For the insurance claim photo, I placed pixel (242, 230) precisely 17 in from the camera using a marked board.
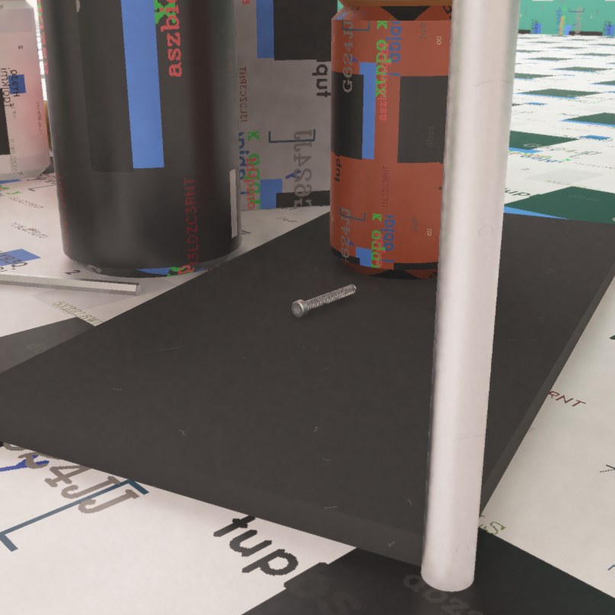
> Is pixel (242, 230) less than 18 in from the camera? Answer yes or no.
yes
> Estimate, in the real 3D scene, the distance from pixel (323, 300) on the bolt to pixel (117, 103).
around 4 in
